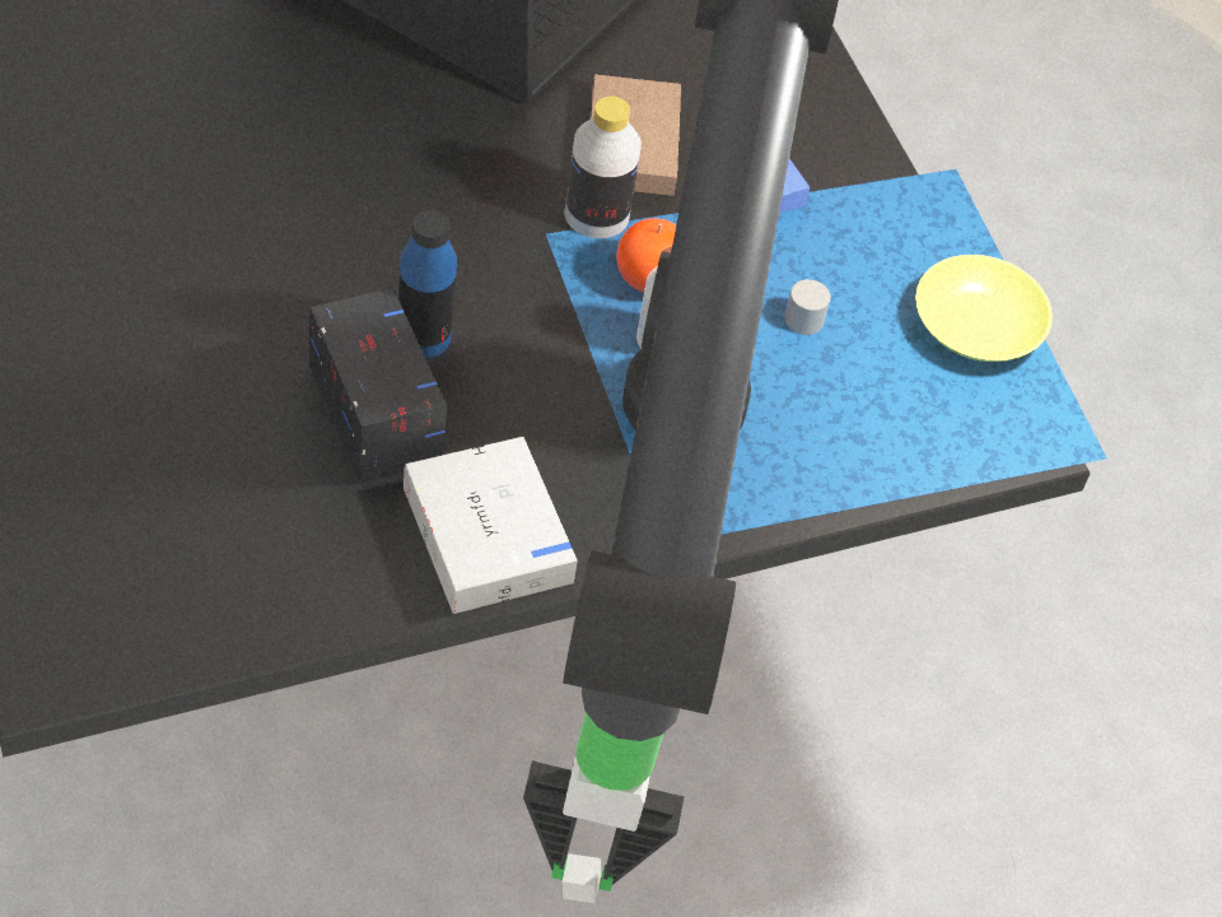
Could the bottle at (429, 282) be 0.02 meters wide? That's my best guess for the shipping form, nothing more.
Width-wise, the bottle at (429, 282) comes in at 0.05 meters.
